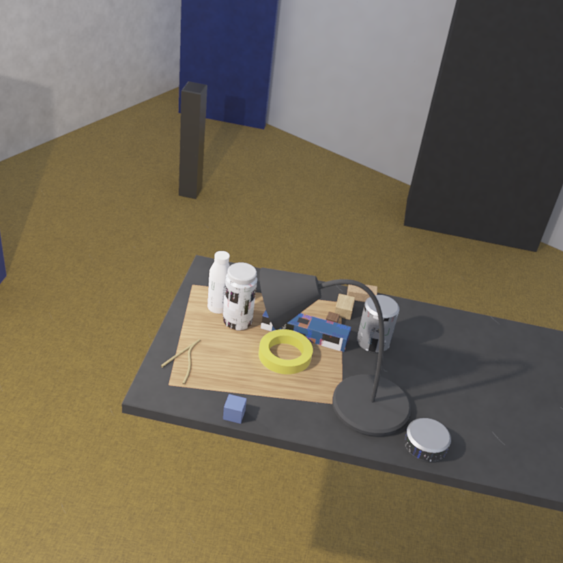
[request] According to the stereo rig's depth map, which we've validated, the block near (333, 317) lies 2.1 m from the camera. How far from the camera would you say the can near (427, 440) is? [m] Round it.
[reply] 1.8 m
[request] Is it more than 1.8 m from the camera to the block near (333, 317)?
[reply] yes
